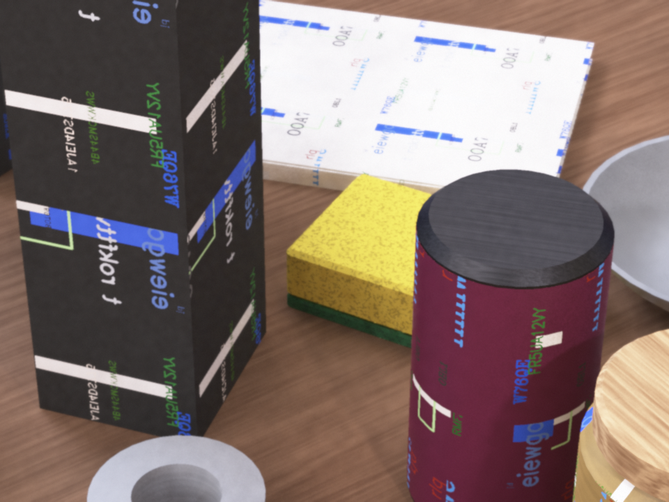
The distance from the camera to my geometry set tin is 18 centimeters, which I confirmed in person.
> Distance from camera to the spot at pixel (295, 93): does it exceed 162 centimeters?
no
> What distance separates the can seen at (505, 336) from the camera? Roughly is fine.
Around 62 centimeters.
